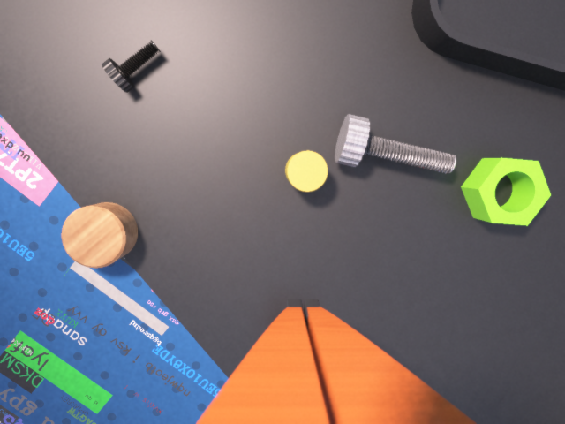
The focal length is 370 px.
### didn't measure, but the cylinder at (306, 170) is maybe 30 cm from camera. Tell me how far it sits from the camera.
21 cm

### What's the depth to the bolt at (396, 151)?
21 cm

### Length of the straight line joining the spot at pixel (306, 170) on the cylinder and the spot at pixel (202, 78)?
9 cm

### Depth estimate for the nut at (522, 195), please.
23 cm

